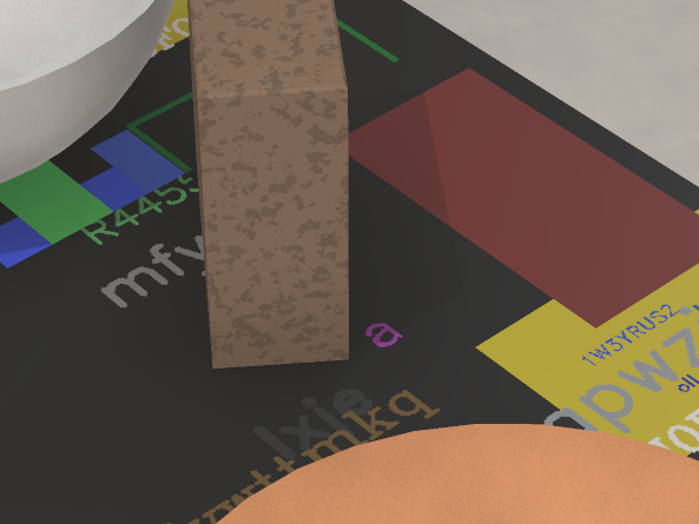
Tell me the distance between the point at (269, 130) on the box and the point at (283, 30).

My estimate is 27 mm.

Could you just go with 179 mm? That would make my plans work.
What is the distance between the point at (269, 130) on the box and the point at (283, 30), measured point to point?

About 27 mm.

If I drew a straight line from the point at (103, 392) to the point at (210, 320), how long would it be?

My estimate is 34 mm.

